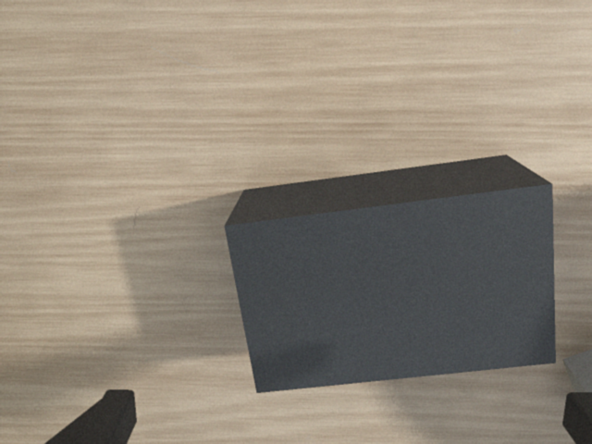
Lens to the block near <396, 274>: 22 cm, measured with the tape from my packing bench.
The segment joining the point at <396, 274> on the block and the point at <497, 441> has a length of 14 cm.
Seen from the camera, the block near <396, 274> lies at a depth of 22 cm.
